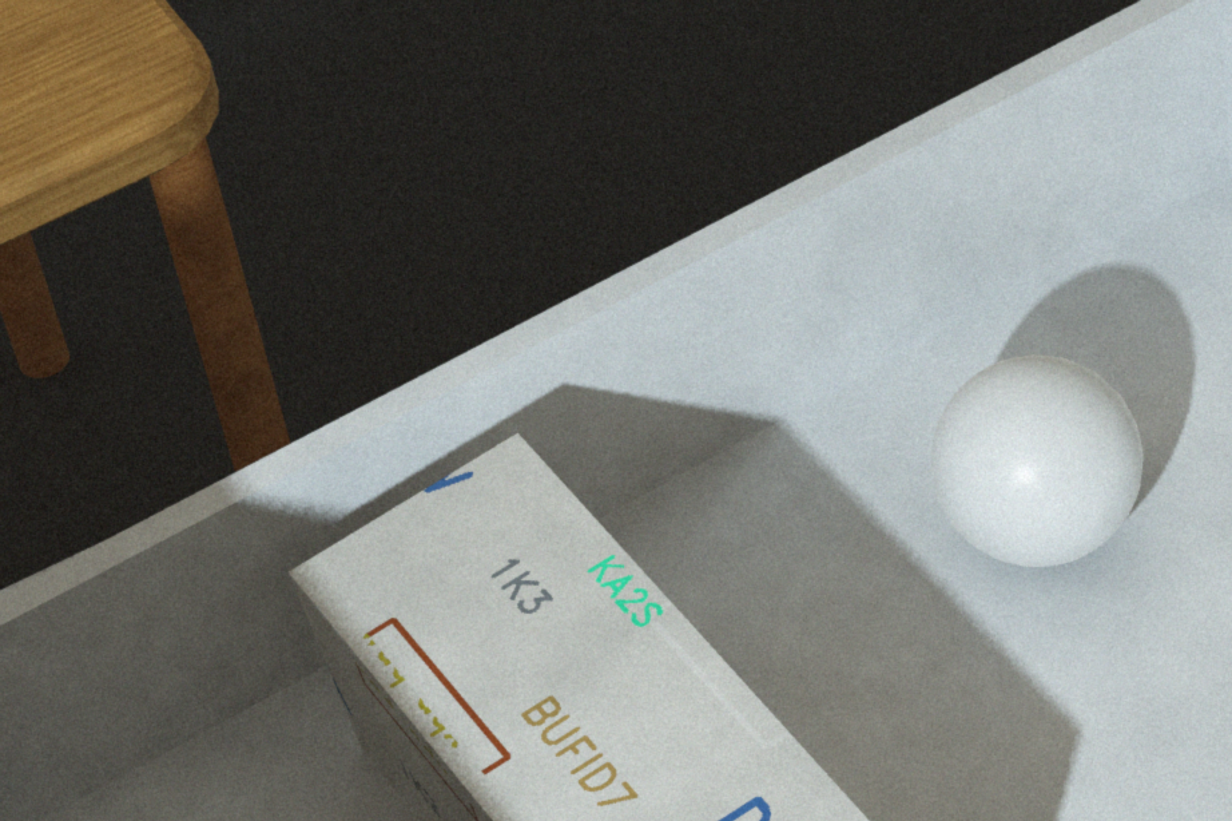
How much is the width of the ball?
5.6 centimetres
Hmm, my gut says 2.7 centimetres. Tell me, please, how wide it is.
5.6 centimetres
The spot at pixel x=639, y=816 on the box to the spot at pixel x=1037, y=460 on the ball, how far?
16.9 centimetres
